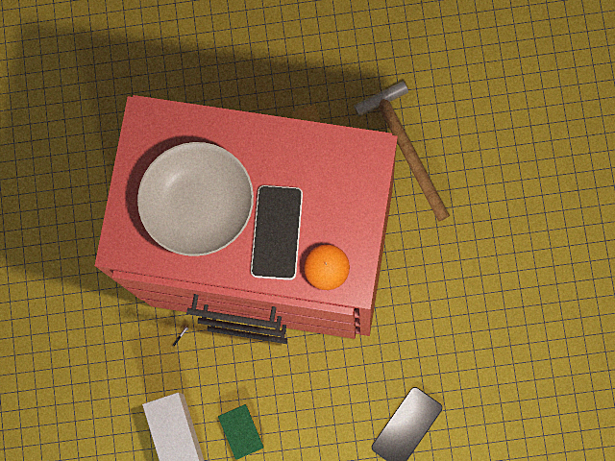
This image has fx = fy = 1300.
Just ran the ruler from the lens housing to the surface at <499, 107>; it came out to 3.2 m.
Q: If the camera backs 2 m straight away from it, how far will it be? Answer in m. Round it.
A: 5.2
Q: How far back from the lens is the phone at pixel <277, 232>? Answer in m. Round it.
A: 2.6
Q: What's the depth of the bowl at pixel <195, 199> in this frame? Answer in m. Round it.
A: 2.6
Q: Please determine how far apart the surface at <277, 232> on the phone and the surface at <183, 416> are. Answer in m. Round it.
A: 0.6
